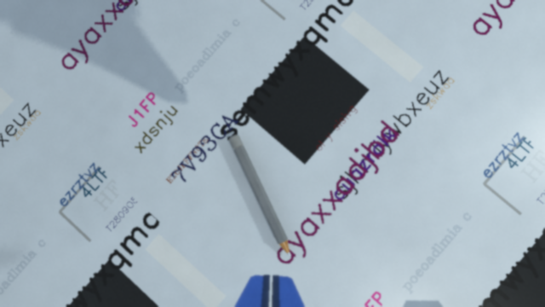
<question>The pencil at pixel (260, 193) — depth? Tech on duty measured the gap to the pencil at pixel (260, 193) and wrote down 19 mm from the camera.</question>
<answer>That 19 mm doesn't fit this picture. I'd estimate 19.2 centimetres.</answer>
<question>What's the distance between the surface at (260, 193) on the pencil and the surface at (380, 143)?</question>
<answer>About 9.5 centimetres.</answer>
